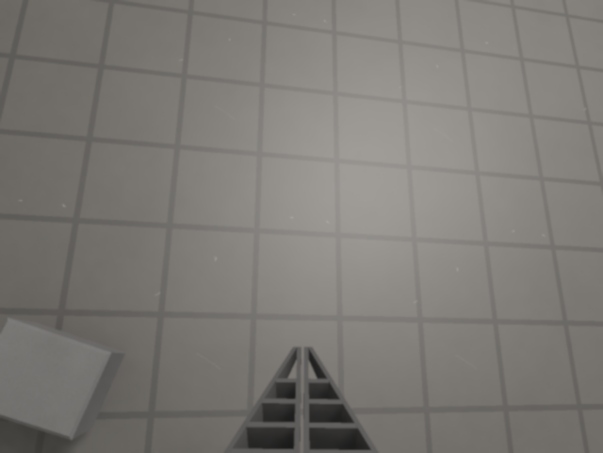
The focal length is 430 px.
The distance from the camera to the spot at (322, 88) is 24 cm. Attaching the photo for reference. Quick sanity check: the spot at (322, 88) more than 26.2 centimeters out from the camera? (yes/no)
No
